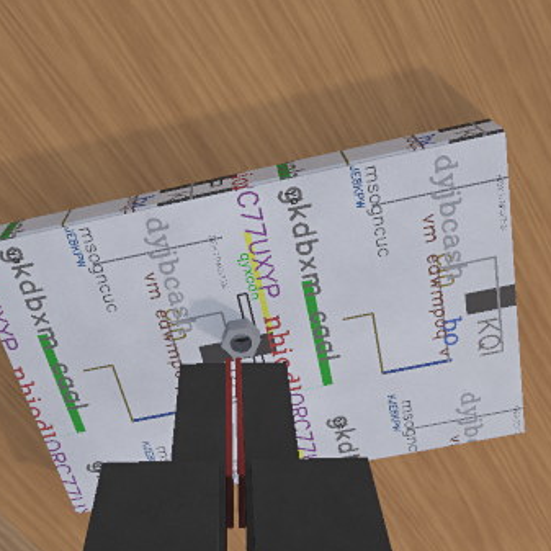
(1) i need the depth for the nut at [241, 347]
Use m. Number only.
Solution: 0.245
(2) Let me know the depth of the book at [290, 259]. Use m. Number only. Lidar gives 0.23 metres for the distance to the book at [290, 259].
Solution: 0.23
